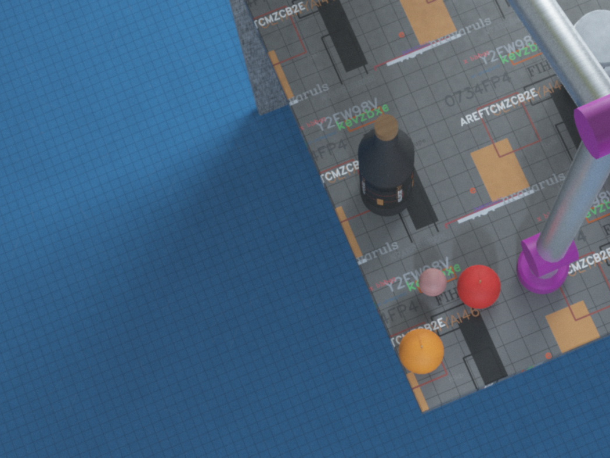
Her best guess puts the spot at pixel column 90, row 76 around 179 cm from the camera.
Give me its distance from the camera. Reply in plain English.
307 cm from the camera.
